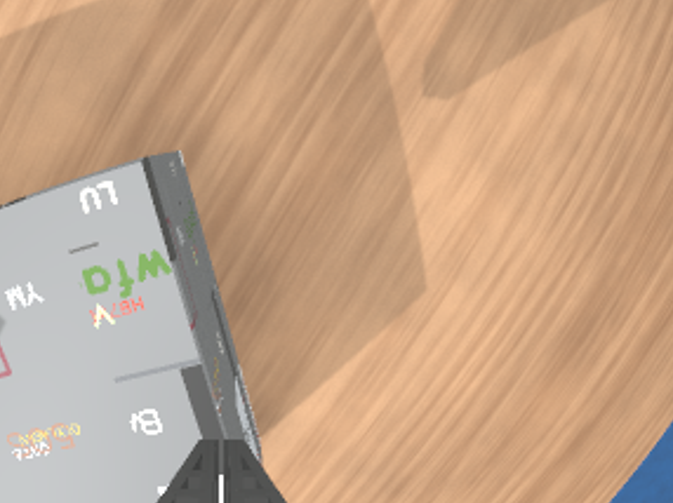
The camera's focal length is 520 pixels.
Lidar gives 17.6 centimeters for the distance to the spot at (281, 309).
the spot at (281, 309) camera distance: 17.6 centimeters.
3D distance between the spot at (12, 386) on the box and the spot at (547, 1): 20.7 centimeters.
